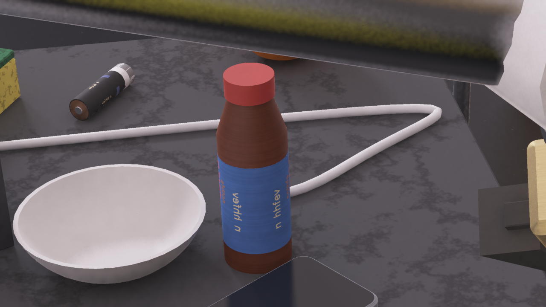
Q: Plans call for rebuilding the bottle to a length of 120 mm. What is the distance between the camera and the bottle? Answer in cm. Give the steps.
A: Real size ≈ 13.2 cm
Endpoints: (247, 62), (259, 273)
Apparent size = √((259 - 247)² + (273 - 62)²) = 211 px
Focal length ≈ 1350 px
Depth = focal length × real size / apparent size = 1350 × 13.2 / 211 = 84.5 cm
